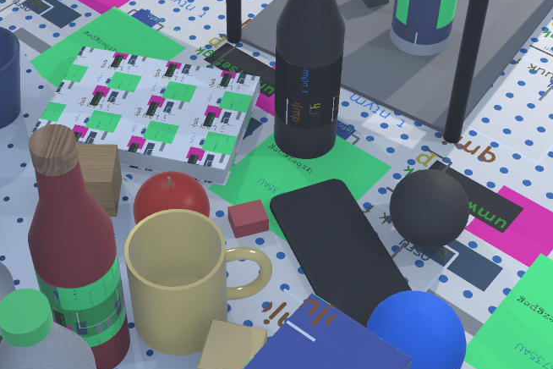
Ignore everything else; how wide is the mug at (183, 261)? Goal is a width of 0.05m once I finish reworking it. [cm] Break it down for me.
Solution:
Distance from the camera ≈ 74.8 cm
Endpoints: (134, 227), (226, 319)
Size in pixels = √((226 - 134)² + (319 - 227)²) = 130 px
Focal length ≈ 960 px
Actual size = distance from the camera · size in pixels / focal length = 74.8 · 130 / 960 = 10.1 cm
